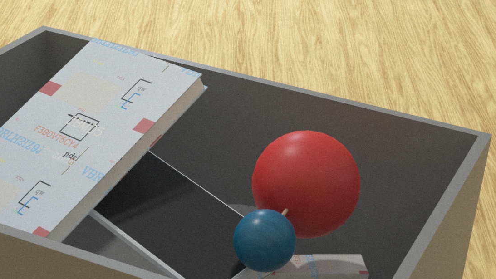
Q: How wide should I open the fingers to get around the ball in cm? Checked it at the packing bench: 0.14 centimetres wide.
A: Roughly 4.2 centimetres. The 0.14 centimetres figure must have the wrong number or unit.
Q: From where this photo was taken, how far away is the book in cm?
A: 78.2 centimetres.
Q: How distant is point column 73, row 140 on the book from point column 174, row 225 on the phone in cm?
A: 10.3 centimetres.
